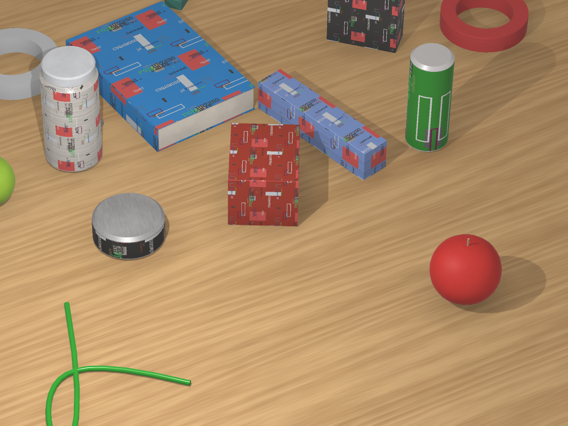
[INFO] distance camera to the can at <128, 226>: 8.6 ft.
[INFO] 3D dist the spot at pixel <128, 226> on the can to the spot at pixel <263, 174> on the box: 0.6 ft.
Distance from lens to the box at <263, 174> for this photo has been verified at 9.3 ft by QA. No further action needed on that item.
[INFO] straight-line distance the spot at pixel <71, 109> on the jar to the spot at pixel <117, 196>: 0.4 ft.
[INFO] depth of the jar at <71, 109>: 9.4 ft.
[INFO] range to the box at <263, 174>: 9.3 ft.
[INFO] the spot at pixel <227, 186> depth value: 9.3 ft.
